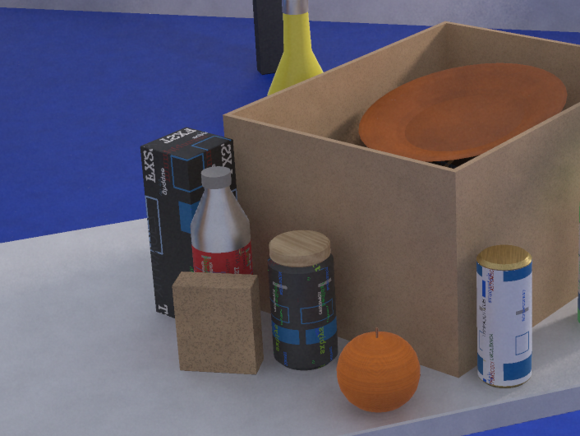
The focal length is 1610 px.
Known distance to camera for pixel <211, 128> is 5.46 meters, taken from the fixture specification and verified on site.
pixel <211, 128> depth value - 5.46 meters
